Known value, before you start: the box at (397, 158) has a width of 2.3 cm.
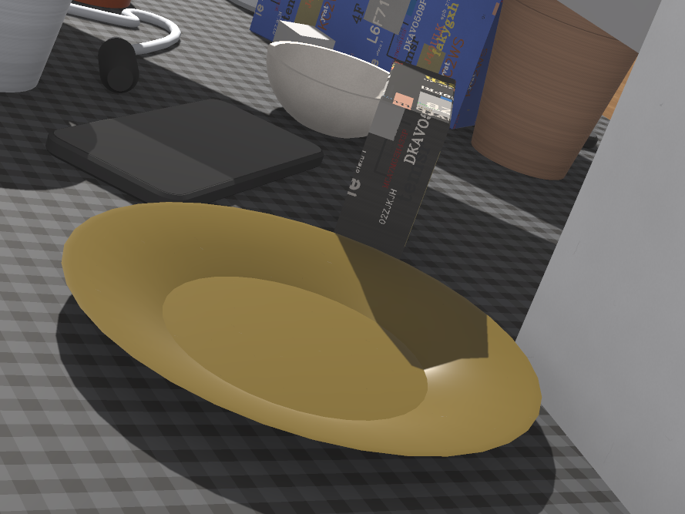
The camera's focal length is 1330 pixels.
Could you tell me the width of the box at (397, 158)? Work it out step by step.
True size: about 2.3 cm, as given
There's nothing to calculate: the width is 2.3 cm.
